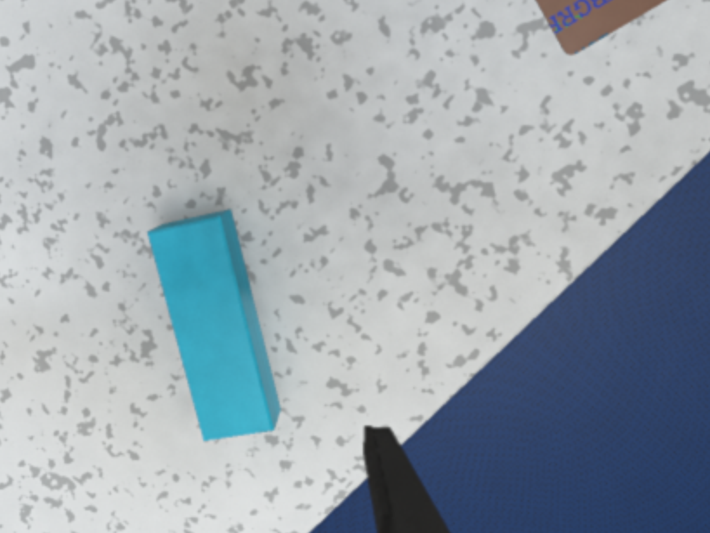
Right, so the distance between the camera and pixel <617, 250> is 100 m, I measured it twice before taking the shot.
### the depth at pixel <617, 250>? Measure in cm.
100 m can't be right. It looks like about 101.4 cm.

